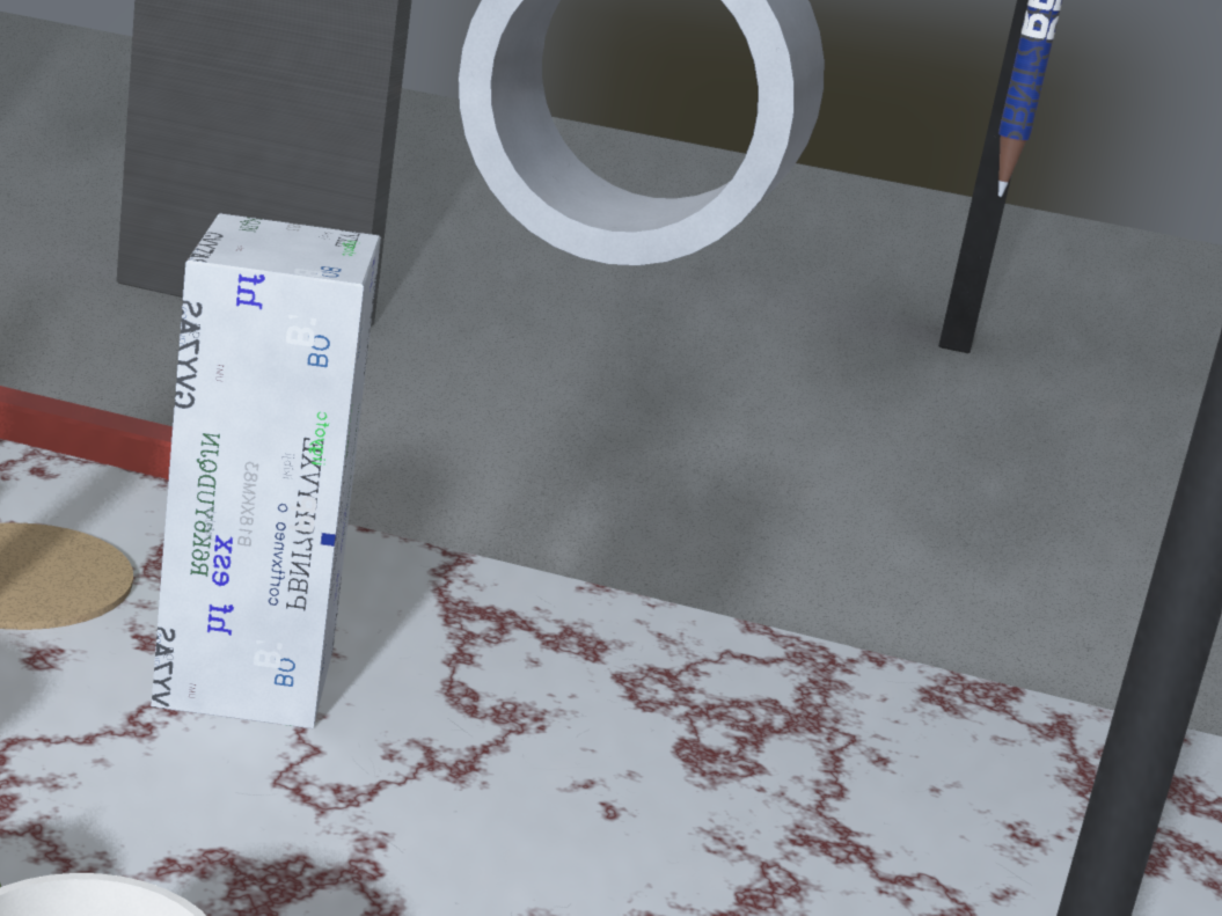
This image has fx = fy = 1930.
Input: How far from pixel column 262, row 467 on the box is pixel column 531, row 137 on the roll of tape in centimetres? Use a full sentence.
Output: Pixel column 531, row 137 on the roll of tape and pixel column 262, row 467 on the box are 25 cm apart.
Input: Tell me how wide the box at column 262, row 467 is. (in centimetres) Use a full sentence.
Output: The width across the box at column 262, row 467 works out to 7 cm.
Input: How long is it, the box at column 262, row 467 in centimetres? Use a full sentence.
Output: The longest visible dimension of the box at column 262, row 467 is 21 cm.
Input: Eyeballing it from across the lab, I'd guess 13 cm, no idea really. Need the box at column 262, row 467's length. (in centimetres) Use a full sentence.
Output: The true length of the box at column 262, row 467, not its pixel size, is 21 cm.
